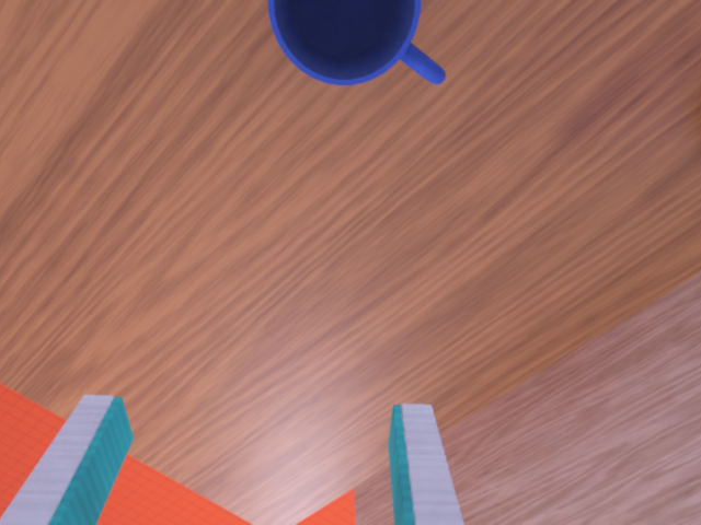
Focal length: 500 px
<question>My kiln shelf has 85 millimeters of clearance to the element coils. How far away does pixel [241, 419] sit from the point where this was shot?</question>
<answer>531 millimeters</answer>
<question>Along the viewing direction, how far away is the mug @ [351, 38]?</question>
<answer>344 millimeters</answer>
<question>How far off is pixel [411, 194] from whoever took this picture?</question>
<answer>407 millimeters</answer>
